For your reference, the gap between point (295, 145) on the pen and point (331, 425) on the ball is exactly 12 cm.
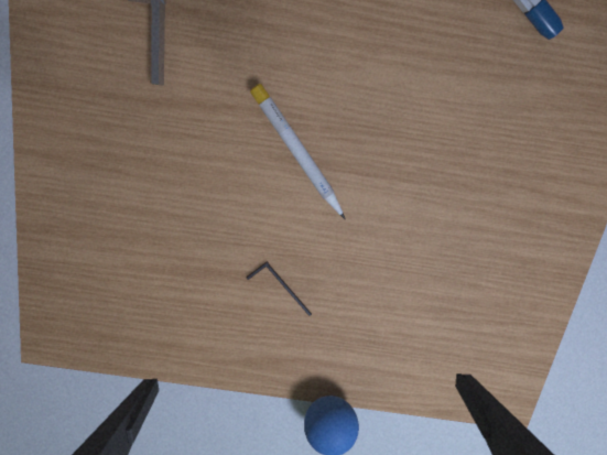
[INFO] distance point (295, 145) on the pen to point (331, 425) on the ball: 12 cm.
